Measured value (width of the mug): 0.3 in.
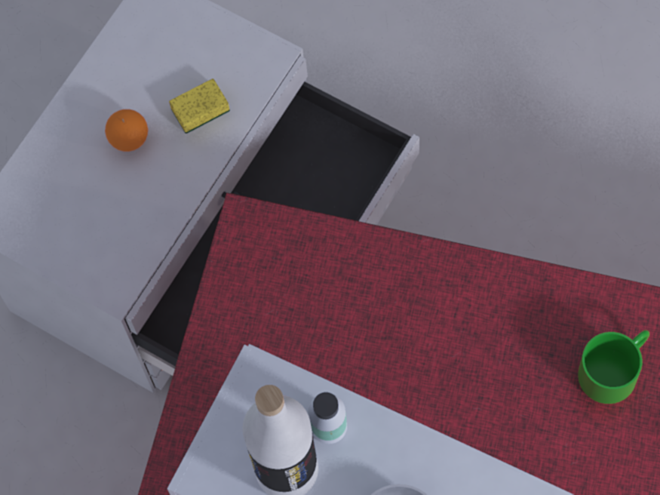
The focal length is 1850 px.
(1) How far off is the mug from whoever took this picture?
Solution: 9.1 feet
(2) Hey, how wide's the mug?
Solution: It looks closer to 0.3 feet, so I'd double-check that 0.3 in.
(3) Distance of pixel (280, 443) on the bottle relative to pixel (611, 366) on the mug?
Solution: 2.9 feet
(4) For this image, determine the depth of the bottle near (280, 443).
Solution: 6.6 feet
